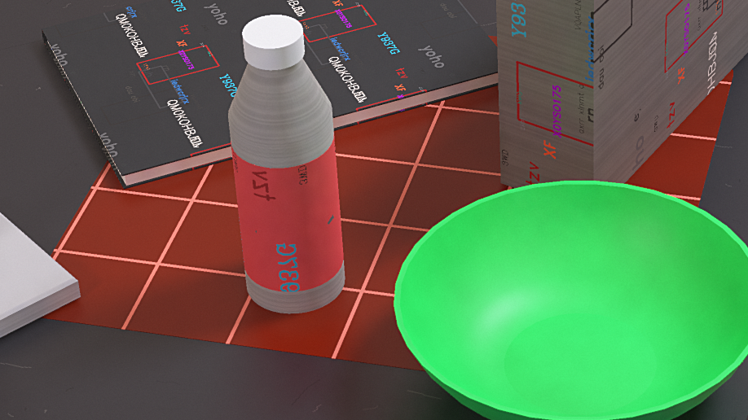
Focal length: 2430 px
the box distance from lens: 1.29 m
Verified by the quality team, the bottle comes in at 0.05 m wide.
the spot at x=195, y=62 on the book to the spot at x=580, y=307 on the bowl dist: 0.31 m
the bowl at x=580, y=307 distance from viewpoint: 1.23 m
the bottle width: 0.05 m
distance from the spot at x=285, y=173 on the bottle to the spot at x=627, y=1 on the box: 0.2 m
